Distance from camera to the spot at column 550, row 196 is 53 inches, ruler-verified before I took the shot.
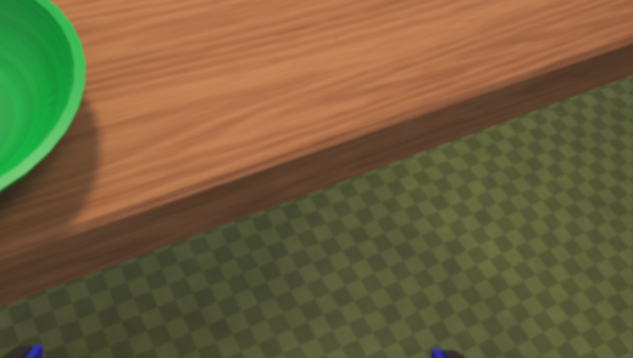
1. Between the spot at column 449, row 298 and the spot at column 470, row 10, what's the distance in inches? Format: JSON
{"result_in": 38.8}
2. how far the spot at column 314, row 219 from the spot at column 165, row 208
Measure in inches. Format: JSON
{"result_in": 40.8}
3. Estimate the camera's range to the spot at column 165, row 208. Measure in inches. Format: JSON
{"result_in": 6.8}
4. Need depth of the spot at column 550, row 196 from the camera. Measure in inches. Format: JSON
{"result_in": 53}
